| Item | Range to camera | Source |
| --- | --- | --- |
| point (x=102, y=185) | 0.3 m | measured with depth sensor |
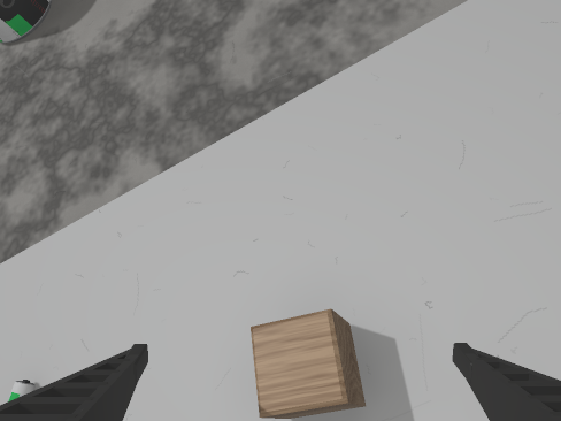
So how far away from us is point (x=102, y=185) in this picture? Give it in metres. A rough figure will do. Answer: That's 0.3 m.
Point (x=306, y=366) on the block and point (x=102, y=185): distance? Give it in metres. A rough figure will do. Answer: It comes to 0.19 m.
